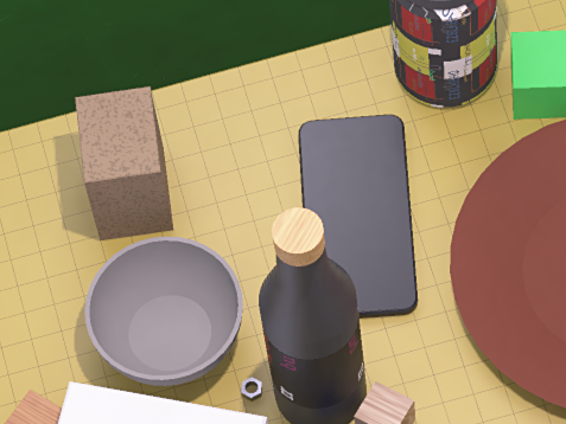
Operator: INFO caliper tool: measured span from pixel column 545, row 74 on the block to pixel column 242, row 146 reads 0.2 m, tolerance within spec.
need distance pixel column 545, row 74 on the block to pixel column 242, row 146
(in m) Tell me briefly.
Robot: Straight line: 0.2 m.
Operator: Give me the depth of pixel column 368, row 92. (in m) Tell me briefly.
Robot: That's 1.93 m.
